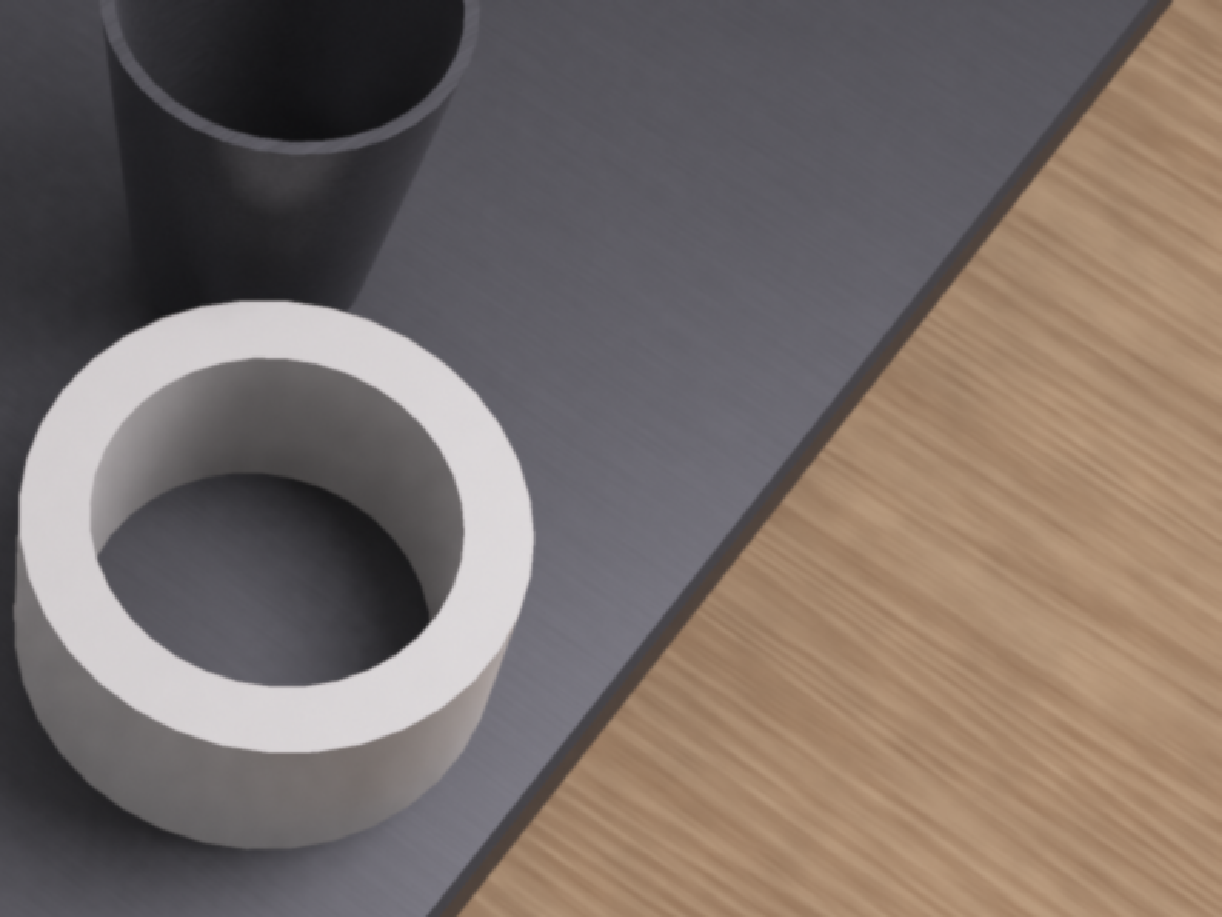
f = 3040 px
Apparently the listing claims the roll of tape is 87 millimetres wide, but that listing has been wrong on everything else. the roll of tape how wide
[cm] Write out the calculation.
Distance from the camera ≈ 60.7 cm
Opposite edges: (21, 493), (502, 653)
Apparent size = √((502 − 21)² + (653 − 493)²) = 507 px
True size = distance from the camera × apparent size ÷ focal length = 60.7 × 507 ÷ 3040 = 10.1 cm
